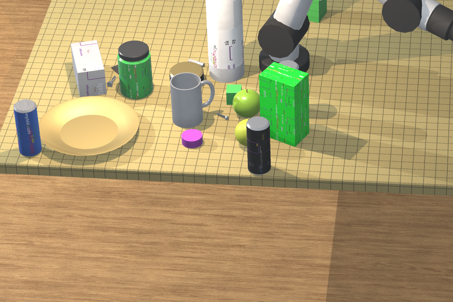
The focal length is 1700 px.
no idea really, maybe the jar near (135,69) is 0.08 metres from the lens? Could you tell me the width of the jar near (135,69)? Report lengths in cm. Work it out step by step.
Distance from the camera: about 413.8 cm
Edge pixels: (118, 71), (151, 68)
Apparent size = sqrt((151 - 118)^2 + (71 - 68)^2) = 33 px
Physical size = distance from the camera * apparent size / focal length = 413.8 * 33 / 1700 = 8.0 cm
